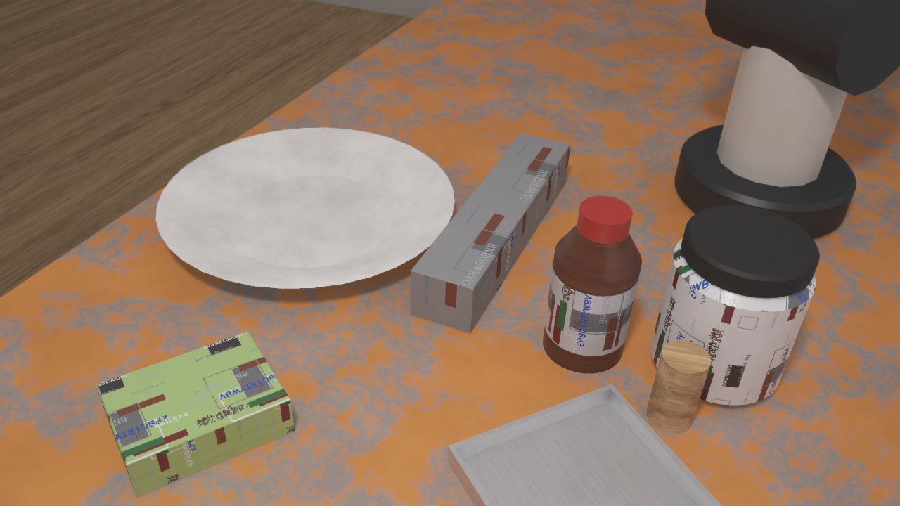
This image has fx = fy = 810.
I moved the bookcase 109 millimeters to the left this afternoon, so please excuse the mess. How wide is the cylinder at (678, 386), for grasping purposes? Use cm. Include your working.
Distance from the camera ≈ 44.8 cm
Endpoints: (654, 380), (701, 392)
Size in pixels = √((701 - 654)² + (392 - 380)²) = 49 px
Actual size = distance from the camera × size in pixels / focal length = 44.8 × 49 / 810 = 2.7 cm
